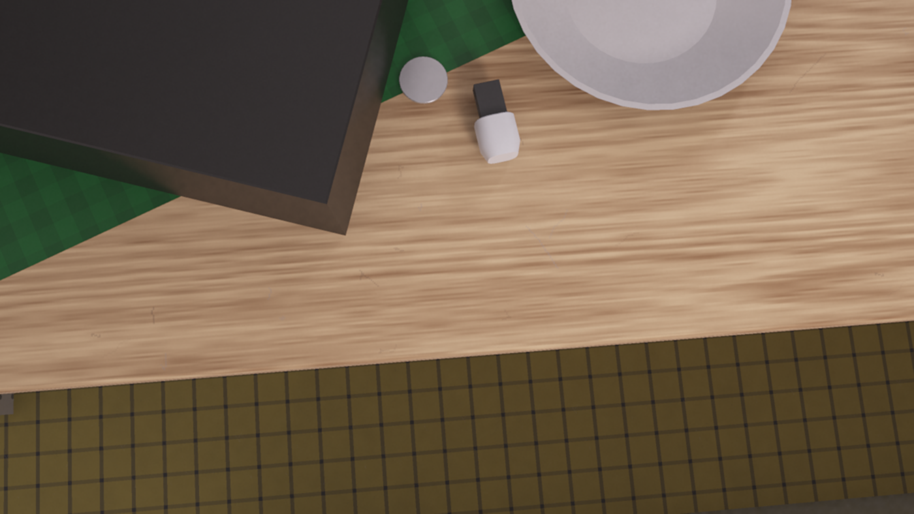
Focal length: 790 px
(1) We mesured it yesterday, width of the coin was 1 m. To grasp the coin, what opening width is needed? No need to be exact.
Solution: Roughly 1 inch. The 1 m figure must have the wrong number or unit.
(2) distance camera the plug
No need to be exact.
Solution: Approx. 15 inches
